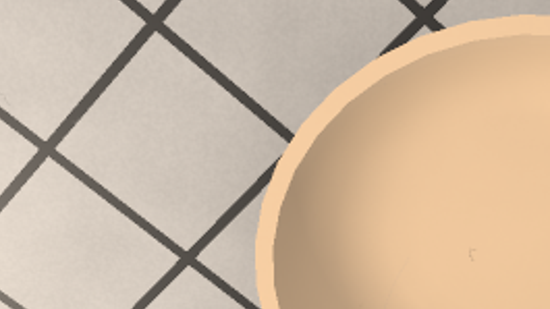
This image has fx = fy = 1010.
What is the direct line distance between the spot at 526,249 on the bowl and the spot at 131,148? ~0.073 metres.
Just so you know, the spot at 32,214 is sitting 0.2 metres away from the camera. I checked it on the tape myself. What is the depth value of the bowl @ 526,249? ~0.184 metres.
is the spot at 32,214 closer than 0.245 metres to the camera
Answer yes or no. Yes.
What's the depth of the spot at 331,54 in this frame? ~0.179 metres.
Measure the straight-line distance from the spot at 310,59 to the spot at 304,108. ~0.009 metres.
